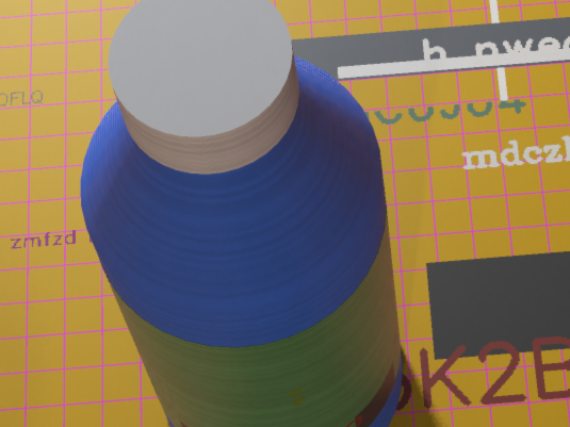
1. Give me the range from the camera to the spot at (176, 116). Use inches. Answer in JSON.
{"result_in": 12.2}
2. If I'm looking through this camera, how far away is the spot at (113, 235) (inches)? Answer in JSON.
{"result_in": 13.6}
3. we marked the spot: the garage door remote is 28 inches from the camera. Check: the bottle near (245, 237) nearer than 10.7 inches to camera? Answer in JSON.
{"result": false}
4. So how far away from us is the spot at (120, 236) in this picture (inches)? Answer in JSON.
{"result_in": 13.5}
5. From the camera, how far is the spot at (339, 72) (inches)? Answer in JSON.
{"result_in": 18.8}
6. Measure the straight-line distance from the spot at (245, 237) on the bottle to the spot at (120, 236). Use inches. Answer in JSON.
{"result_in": 1}
